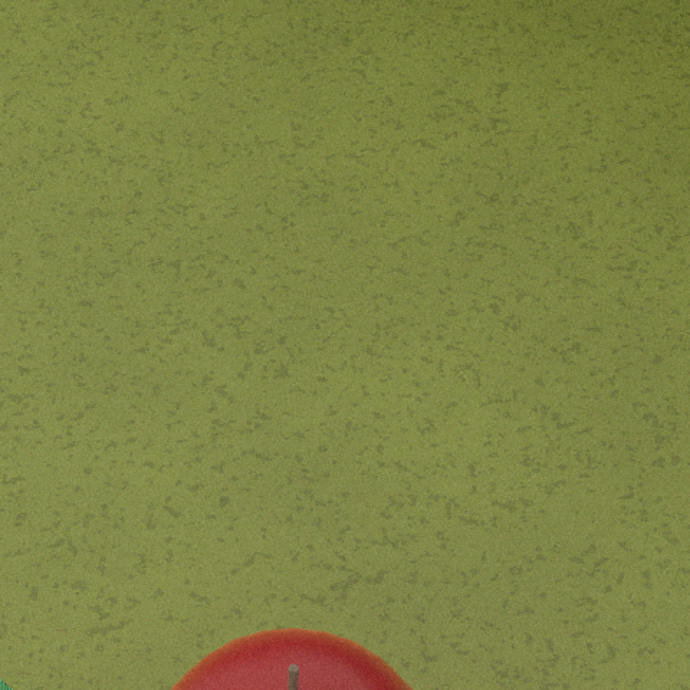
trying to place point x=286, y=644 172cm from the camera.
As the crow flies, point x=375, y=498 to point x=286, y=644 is 13cm.
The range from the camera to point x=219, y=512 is 71cm.
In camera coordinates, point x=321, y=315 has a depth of 78cm.
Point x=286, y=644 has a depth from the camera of 59cm.
